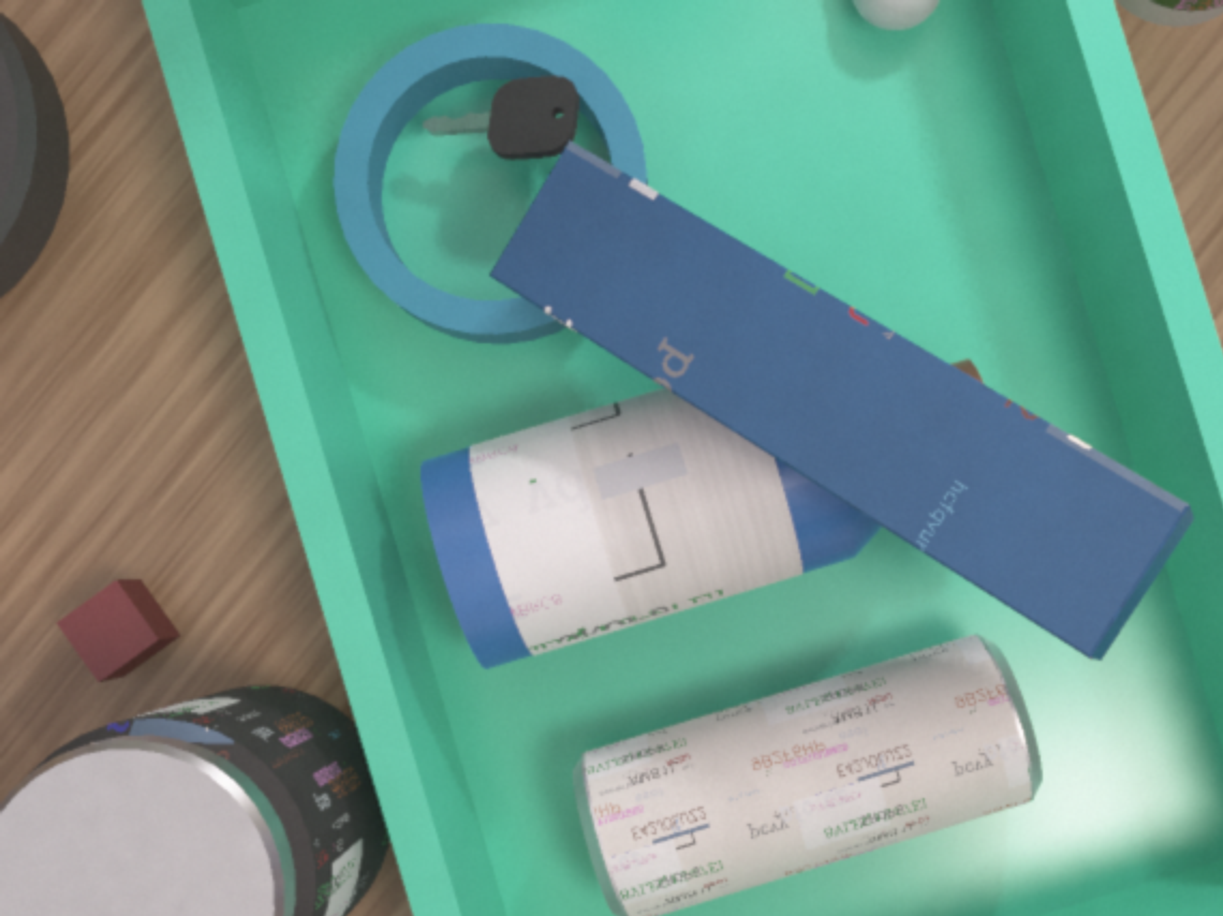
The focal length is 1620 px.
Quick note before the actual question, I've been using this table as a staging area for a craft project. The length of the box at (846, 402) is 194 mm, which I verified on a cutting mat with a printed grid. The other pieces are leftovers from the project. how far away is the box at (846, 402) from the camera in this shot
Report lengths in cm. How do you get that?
Actual size ≈ 19.4 cm (your figure)
Edge pixels: (525, 213), (1149, 587)
Size in the image = sqrt((1149 - 525)^2 + (587 - 213)^2) = 727 px
Distance = focal length * actual size / size in the image = 1620 * 19.4 / 727 = 43.2 cm
